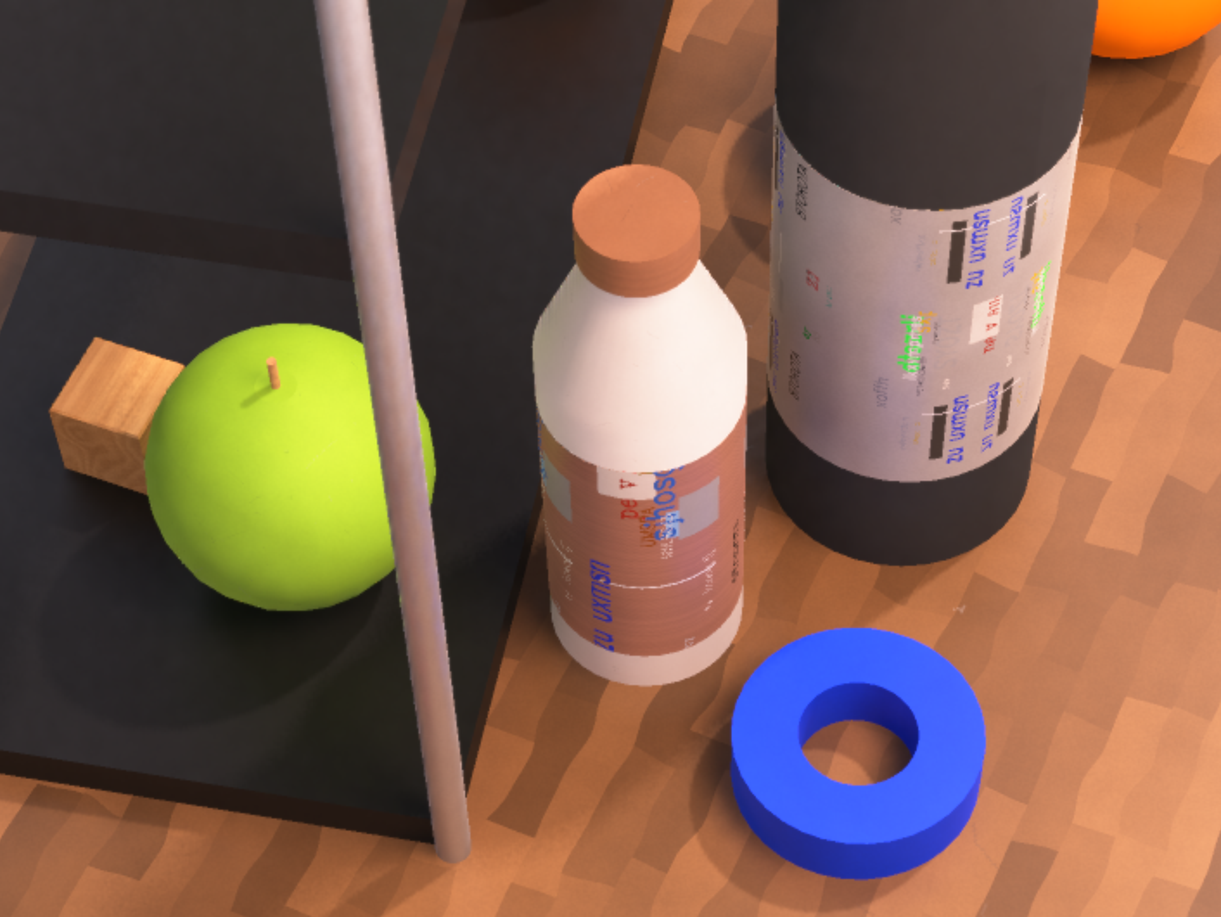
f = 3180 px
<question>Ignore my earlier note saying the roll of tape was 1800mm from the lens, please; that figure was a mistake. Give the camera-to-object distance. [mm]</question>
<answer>826mm</answer>
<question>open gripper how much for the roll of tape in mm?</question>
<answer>66mm</answer>
